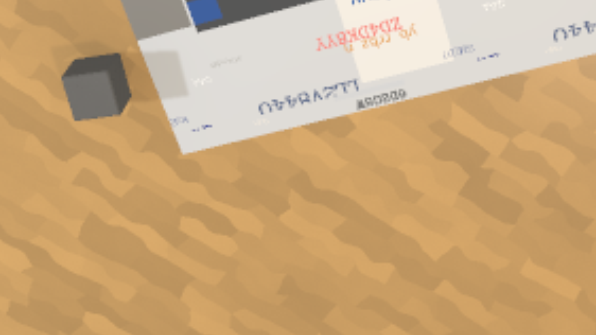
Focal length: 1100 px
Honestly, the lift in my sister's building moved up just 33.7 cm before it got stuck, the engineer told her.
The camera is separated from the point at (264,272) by 50.4 cm.
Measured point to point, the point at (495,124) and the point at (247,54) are 10.7 cm apart.
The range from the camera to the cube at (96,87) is 44.5 cm.
